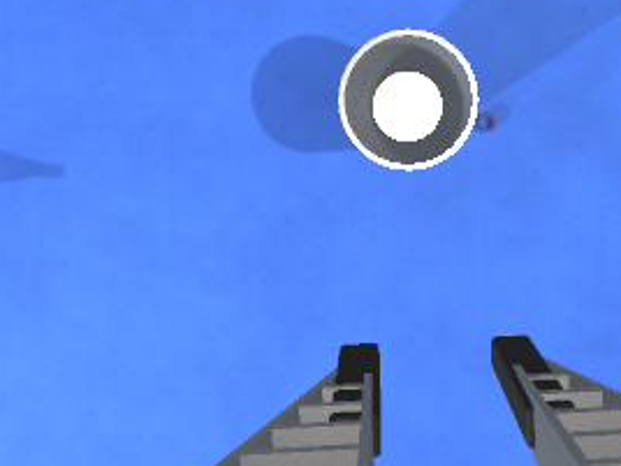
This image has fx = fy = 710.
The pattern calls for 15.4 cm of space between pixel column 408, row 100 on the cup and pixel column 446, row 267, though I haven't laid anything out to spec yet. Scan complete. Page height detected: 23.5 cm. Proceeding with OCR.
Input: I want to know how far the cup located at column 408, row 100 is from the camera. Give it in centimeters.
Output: Roughly 48.5 cm
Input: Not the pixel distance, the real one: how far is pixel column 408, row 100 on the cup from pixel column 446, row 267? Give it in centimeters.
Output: Roughly 12.2 cm
